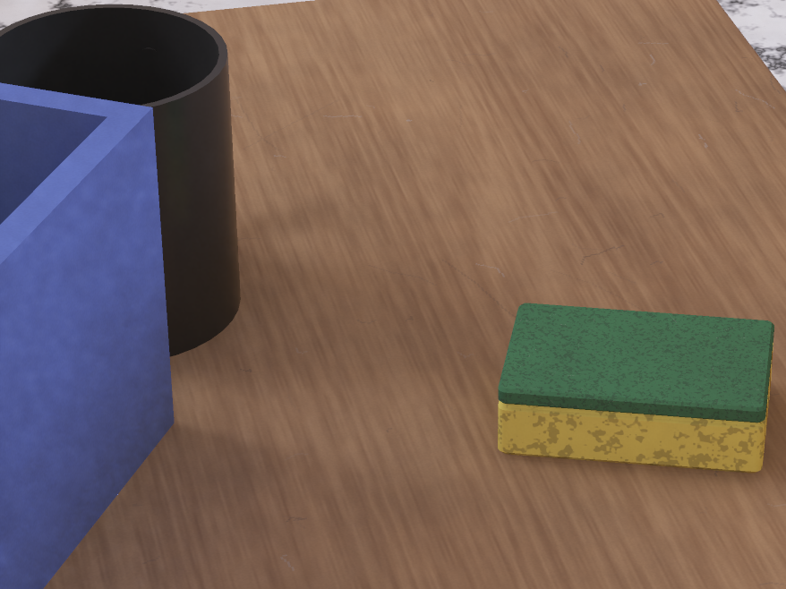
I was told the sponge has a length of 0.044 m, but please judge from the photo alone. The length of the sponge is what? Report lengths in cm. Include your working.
Depth: about 93.8 cm
Edge pixels: (501, 376), (768, 397)
Apparent span = sqrt((768 - 501)^2 + (397 - 376)^2) = 268 px
Focal length: about 2830 px
Real span = depth * apparent span / focal length = 93.8 * 268 / 2830 = 8.9 cm
